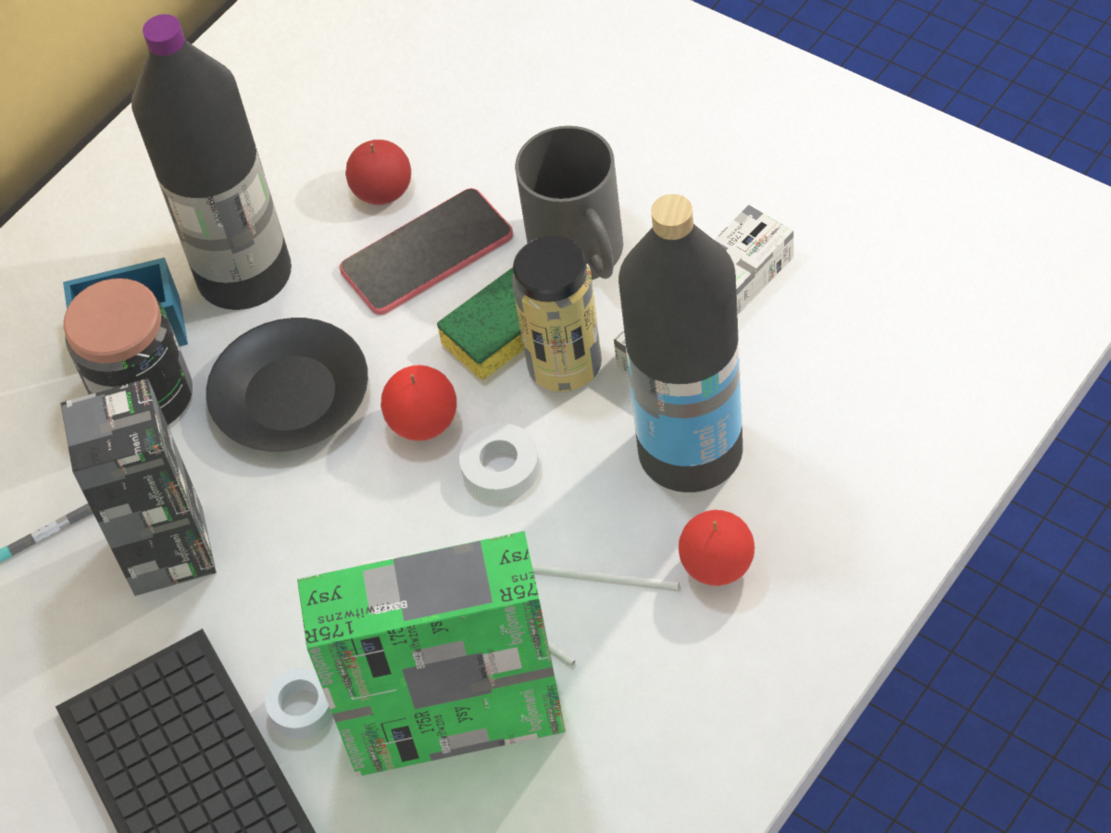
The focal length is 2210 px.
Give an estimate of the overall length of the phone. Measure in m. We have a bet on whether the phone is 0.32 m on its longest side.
approximately 0.15 m

